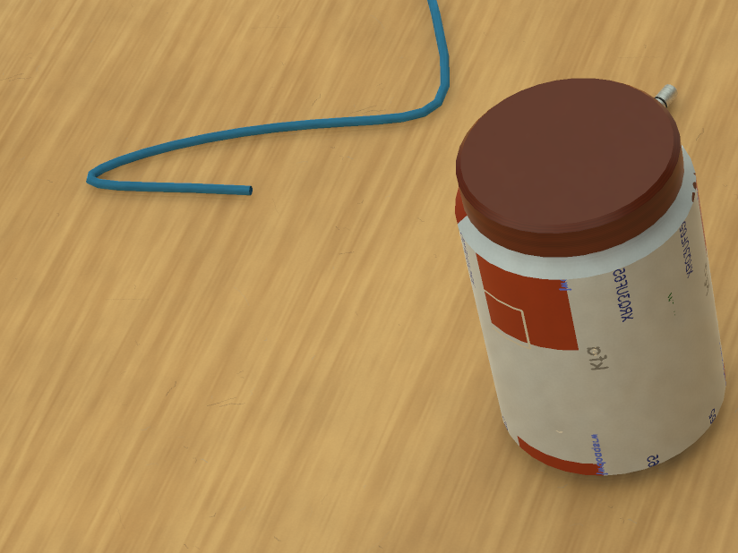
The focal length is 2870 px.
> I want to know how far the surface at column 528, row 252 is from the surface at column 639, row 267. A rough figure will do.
0.04 metres
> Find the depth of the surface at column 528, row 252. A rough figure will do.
0.93 metres
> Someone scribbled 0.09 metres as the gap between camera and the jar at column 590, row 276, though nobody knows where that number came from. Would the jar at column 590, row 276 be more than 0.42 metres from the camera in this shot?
Yes
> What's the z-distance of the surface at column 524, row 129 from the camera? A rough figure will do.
0.96 metres
